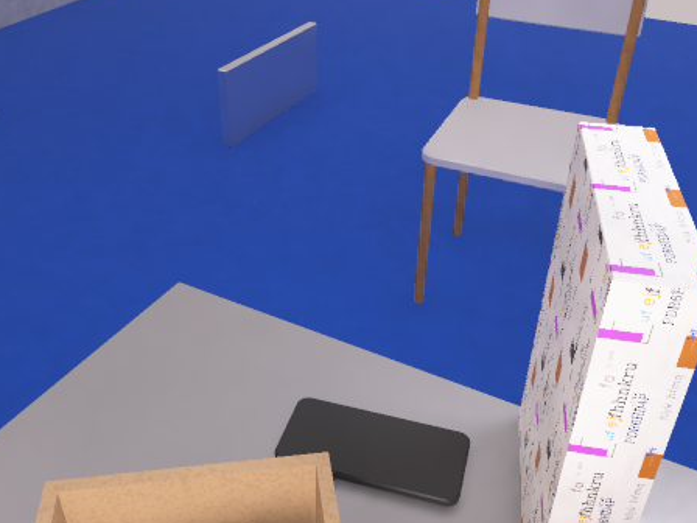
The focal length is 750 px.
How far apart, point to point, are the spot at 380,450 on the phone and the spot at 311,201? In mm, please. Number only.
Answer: 1922
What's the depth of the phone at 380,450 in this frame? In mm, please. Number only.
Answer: 642
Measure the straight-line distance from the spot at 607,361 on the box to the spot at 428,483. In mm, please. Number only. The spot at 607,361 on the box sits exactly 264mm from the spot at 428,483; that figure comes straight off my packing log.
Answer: 264
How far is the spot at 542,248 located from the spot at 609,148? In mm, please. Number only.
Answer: 1886
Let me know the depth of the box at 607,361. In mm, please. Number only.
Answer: 396
